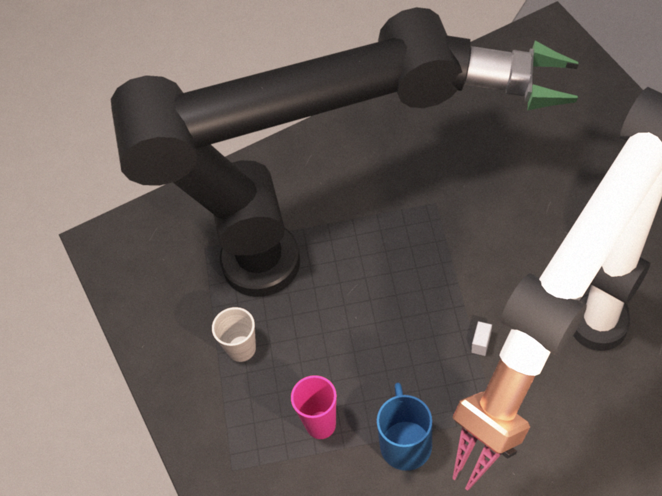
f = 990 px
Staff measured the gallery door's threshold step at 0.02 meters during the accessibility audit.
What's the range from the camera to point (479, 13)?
roughly 3.2 meters
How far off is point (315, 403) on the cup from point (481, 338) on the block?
roughly 0.3 meters
